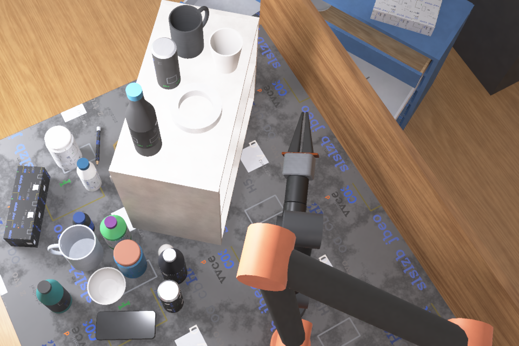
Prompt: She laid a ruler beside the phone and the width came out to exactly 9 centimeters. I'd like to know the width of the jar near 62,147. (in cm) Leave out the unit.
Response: 9

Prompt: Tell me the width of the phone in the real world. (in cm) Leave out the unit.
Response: 9

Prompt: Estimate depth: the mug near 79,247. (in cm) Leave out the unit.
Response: 224

